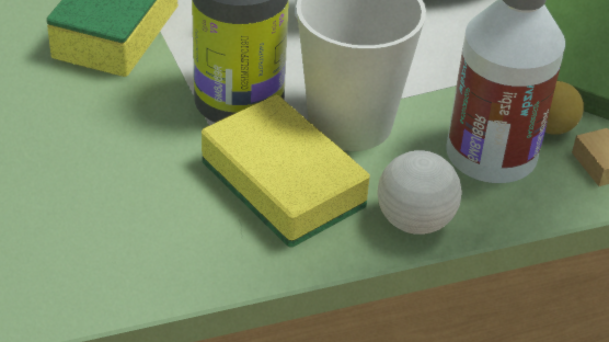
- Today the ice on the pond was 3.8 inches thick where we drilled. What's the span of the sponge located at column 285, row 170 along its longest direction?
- 4.4 inches
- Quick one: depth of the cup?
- 32.6 inches
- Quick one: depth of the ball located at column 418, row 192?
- 31.2 inches
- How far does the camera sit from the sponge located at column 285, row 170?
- 32.6 inches
